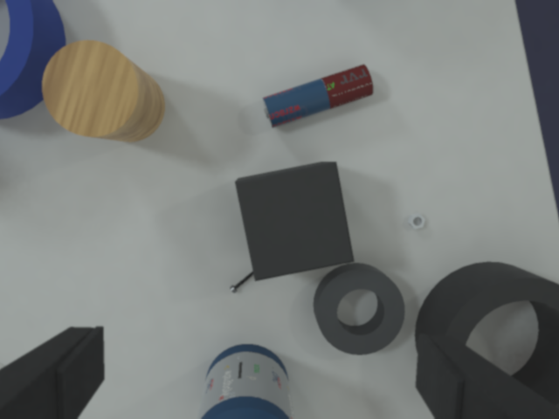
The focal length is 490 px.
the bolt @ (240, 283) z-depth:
33.9 centimetres.
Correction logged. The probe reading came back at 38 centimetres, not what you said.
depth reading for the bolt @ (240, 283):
38 centimetres.
